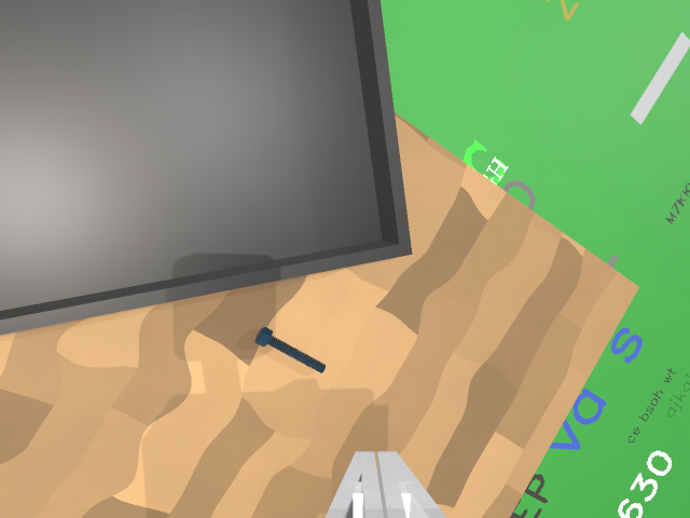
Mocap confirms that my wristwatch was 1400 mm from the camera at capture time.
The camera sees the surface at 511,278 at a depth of 256 mm.
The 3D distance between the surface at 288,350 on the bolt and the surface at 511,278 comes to 128 mm.
